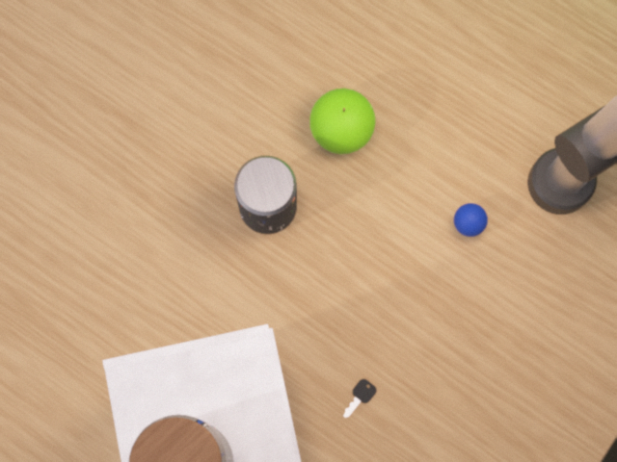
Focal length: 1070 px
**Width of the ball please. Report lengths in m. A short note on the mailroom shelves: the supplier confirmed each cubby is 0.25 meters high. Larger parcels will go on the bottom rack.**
About 0.04 meters

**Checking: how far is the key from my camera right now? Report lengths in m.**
About 1.31 meters

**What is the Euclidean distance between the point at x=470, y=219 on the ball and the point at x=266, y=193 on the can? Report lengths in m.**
About 0.26 meters

